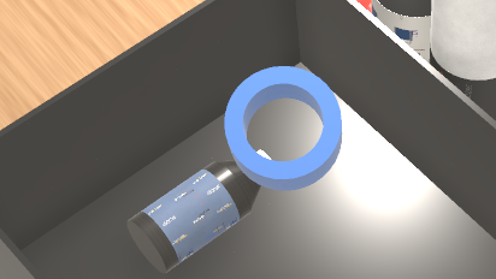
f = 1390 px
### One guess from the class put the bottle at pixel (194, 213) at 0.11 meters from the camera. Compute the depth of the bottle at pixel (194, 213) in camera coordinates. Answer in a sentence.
The bottle at pixel (194, 213) sits about 1.32 meters away.

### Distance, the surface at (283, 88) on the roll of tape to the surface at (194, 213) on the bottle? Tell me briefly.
Around 0.15 meters, point to point.

